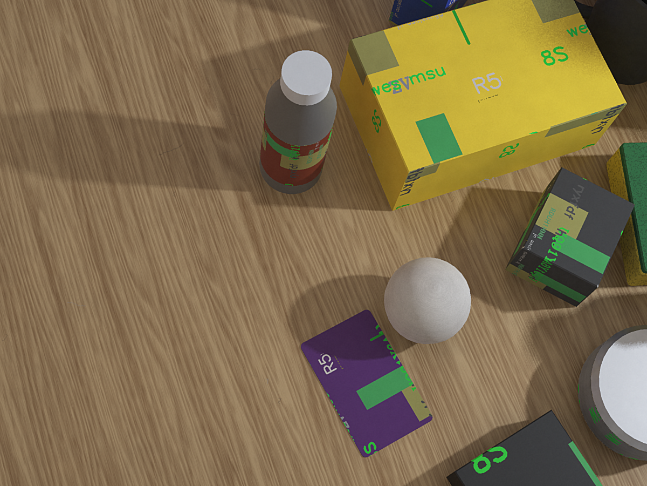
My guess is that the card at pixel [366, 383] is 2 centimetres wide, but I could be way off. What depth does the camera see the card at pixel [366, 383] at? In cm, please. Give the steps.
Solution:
Actual size ~ 5.3 cm
Edge pixels: (332, 401), (400, 362)
Size in pixels = sqrt((400 - 332)**2 + (401 - 362)**2) = 78 px
Focal length ~ 1080 px
Depth = focal length * actual size / size in pixels = 1080 * 5.3 / 78 = 73.4 cm
